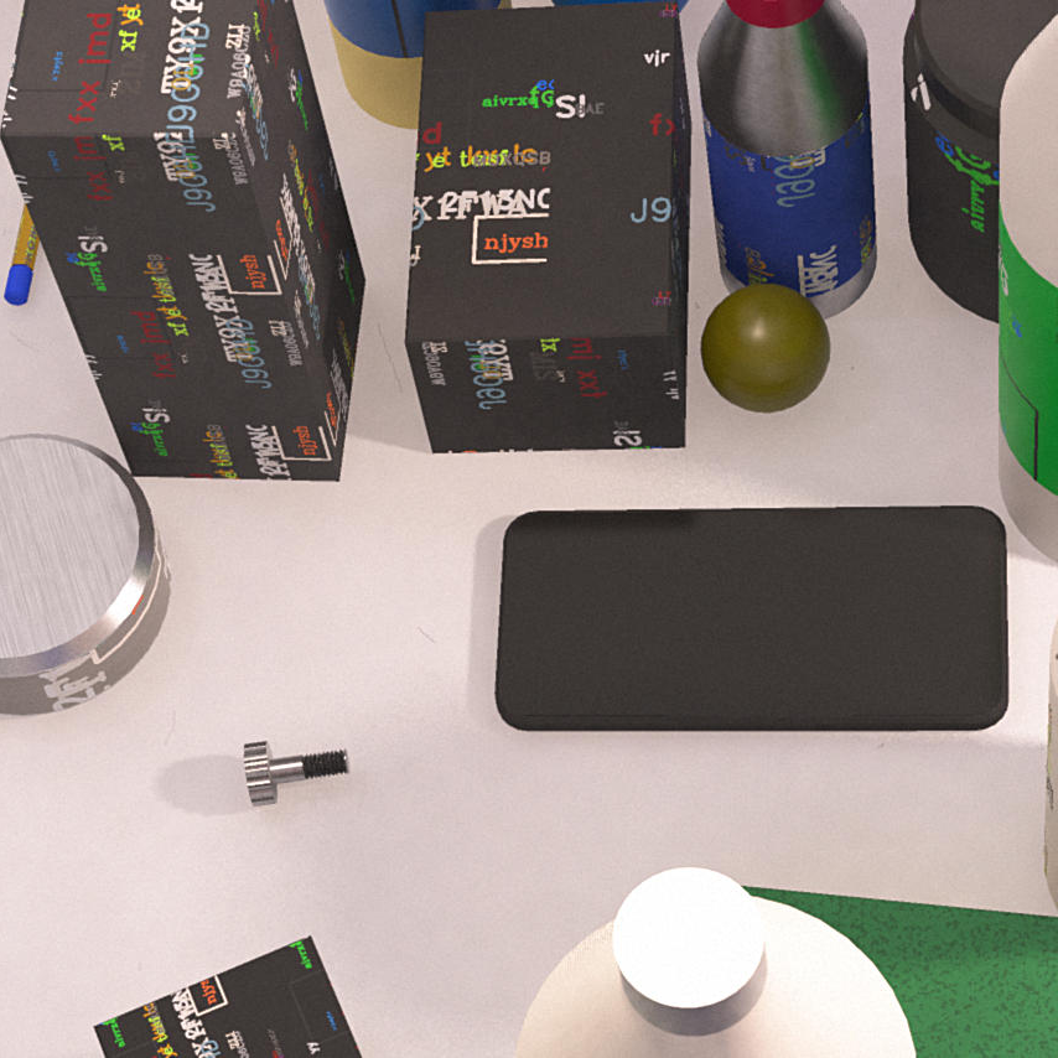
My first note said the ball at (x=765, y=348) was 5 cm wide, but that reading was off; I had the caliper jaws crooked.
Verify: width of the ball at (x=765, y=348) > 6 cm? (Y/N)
N
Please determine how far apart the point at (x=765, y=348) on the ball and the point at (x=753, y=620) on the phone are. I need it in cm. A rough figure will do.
roughly 8 cm
